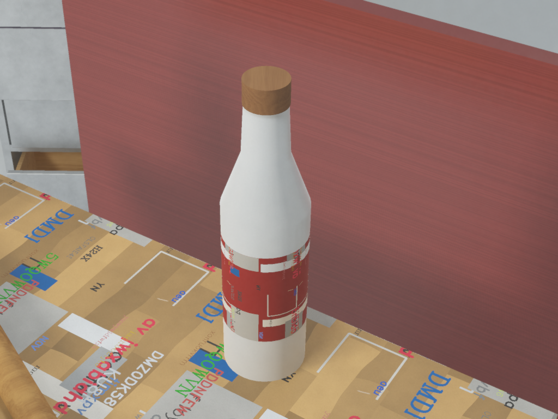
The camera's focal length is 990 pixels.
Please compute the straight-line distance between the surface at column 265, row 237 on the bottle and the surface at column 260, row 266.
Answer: 0.024 m
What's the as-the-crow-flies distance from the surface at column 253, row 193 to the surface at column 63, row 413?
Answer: 0.211 m
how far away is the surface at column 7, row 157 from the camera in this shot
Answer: 1.943 m
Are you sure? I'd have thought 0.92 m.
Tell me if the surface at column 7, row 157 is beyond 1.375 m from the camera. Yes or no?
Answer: yes
